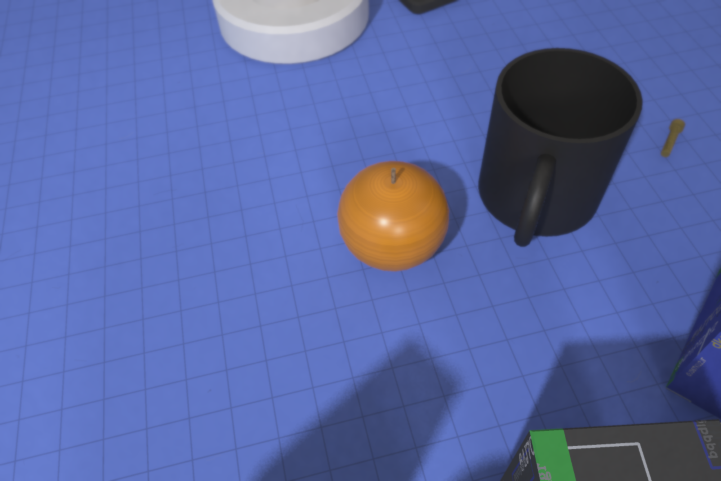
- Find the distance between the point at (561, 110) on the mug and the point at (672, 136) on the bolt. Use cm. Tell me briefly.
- Roughly 8.9 cm in a straight line.
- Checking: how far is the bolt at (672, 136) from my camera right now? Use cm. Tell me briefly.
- The depth is 41.2 cm.
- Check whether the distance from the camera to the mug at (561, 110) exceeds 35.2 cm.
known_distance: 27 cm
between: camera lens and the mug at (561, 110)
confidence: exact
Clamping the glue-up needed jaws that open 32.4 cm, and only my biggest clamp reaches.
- No
